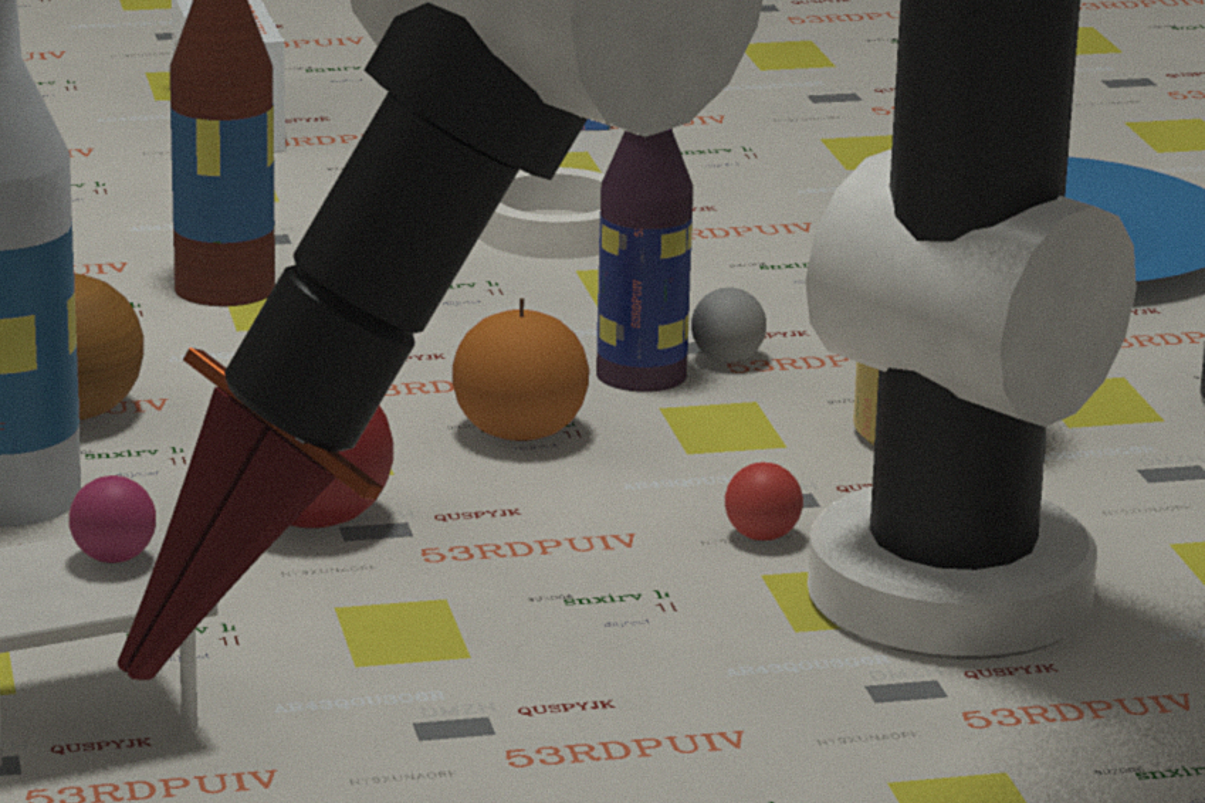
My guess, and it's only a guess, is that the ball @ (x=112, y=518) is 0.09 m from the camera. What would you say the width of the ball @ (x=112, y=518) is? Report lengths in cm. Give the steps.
Depth ~ 163.3 cm
Opposite edges: (68, 519), (155, 519)
Apparent span = 155 - 68 = 87 px
Focal length ~ 3620 px
Physical span = depth * apparent span / focal length = 163.3 * 87 / 3620 = 3.9 cm
